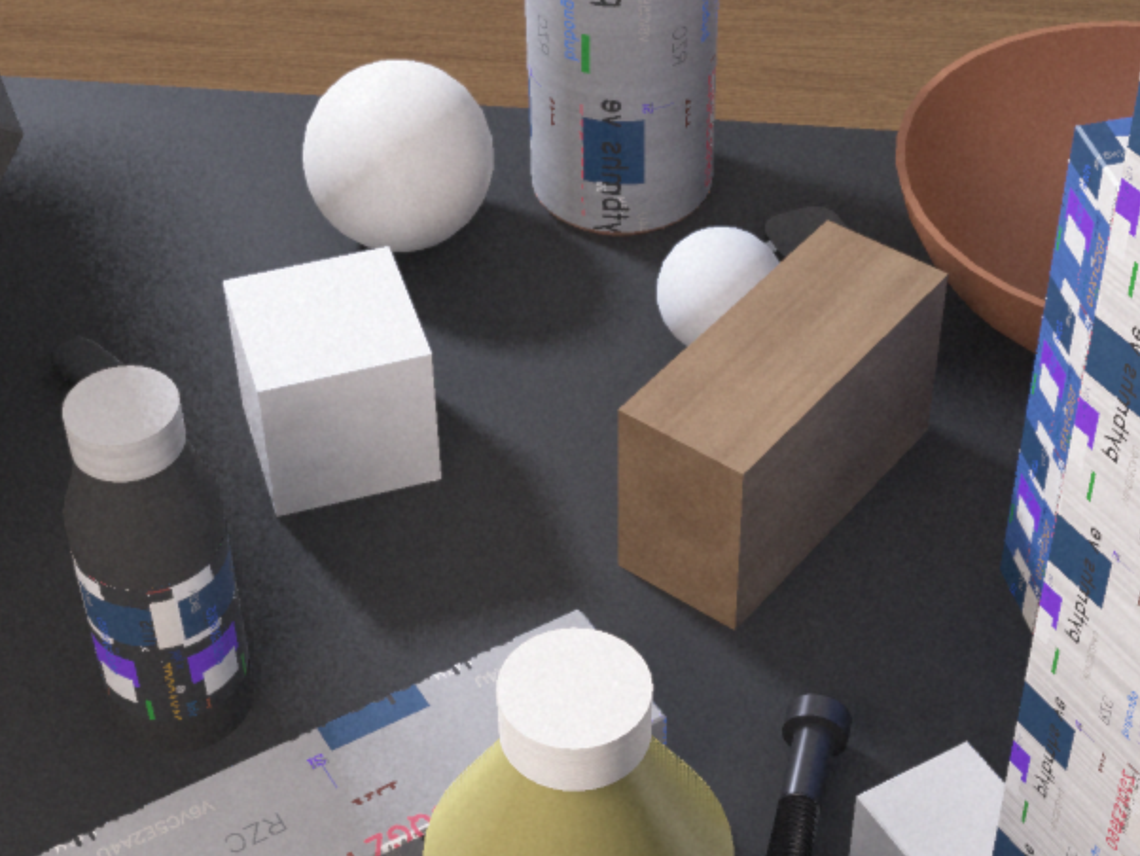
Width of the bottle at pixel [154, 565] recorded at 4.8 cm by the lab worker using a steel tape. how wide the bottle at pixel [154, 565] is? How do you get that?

Actual size ≈ 4.8 cm (as stated)
Answer: 4.8 cm
